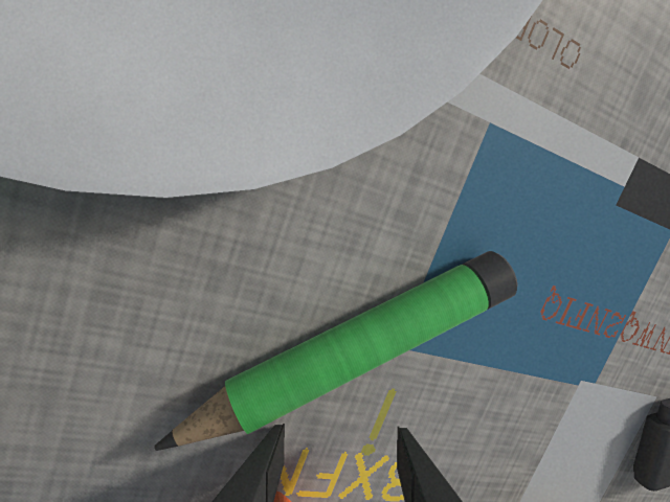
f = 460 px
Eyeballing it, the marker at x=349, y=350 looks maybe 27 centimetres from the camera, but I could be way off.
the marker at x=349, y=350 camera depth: 12.6 centimetres
